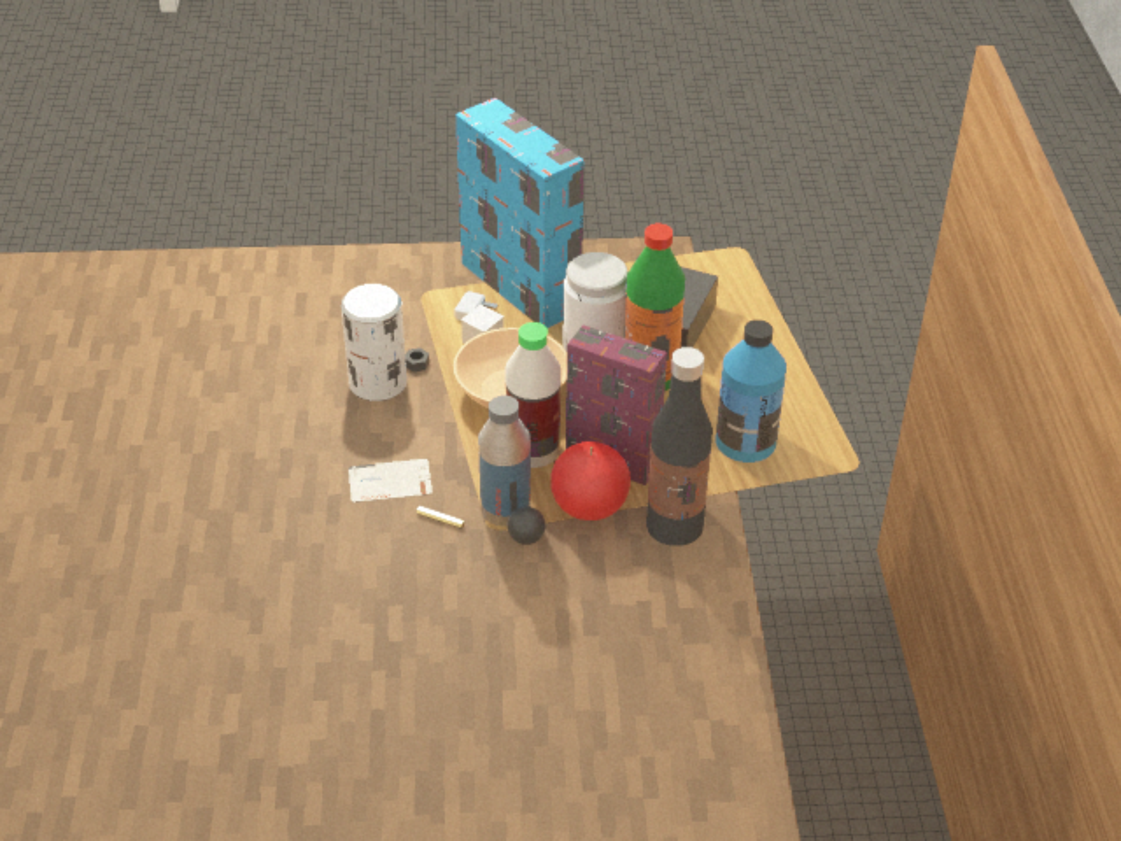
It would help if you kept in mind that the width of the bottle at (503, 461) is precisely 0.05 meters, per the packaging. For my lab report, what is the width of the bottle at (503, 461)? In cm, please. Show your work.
True size ≈ 5.0 cm (as stated)
No estimate is needed, so the answer is 5.0 cm.
